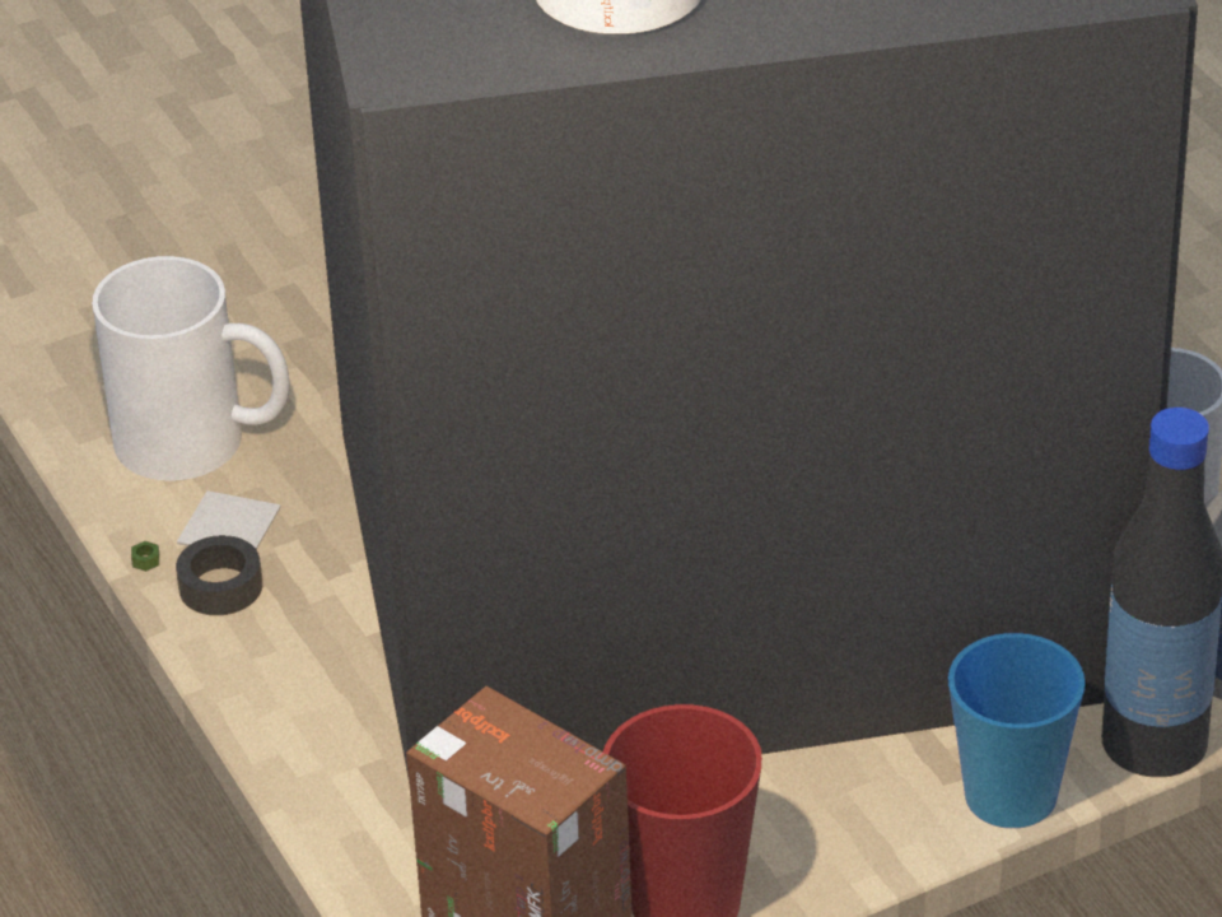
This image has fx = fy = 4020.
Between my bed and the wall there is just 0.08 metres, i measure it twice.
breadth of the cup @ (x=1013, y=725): 0.06 metres
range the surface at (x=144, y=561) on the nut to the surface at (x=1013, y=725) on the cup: 0.55 metres
